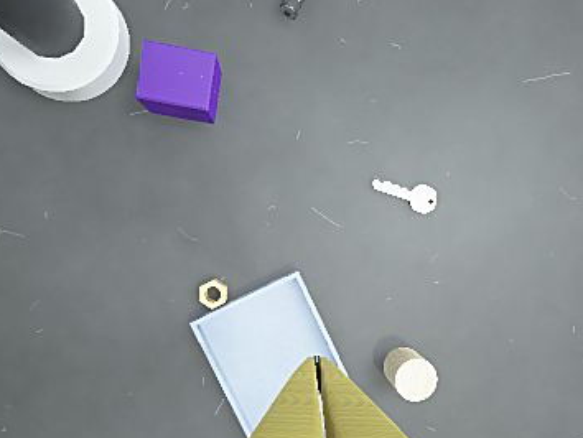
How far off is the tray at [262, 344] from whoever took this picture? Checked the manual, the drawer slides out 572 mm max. 248 mm
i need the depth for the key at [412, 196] 262 mm
